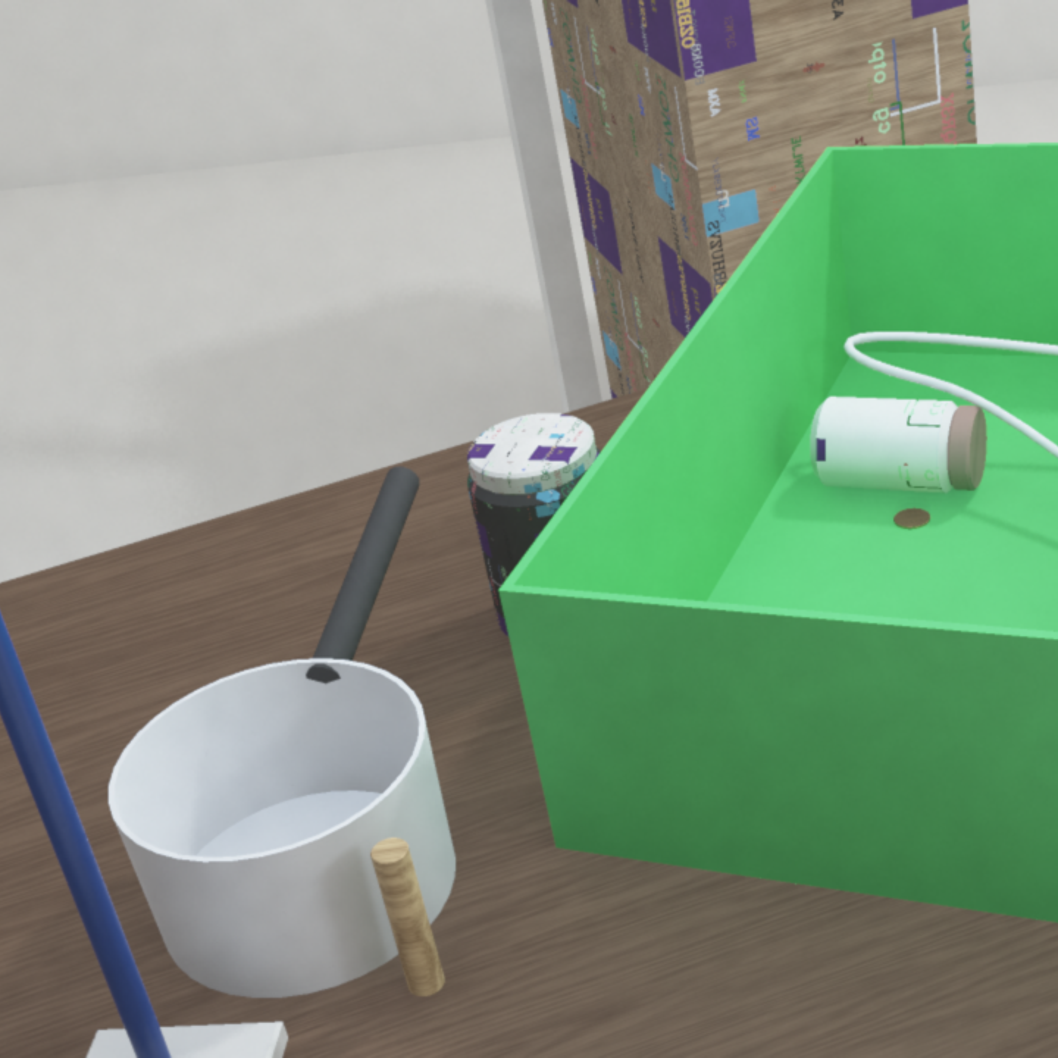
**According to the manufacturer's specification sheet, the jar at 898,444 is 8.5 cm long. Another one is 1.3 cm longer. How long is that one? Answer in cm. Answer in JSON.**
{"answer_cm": 9.8}

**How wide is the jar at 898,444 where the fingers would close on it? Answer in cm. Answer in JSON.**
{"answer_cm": 4.4}

